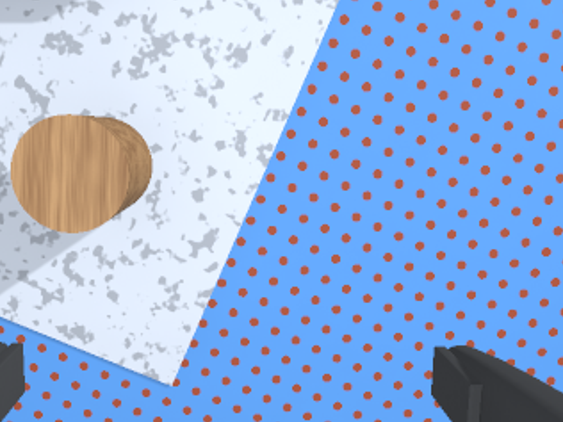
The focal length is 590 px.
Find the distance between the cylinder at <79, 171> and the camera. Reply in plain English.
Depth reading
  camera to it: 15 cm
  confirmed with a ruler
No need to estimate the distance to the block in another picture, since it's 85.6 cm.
I'll go with the given 15 cm.
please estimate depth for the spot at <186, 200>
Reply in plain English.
That's 19.1 cm.
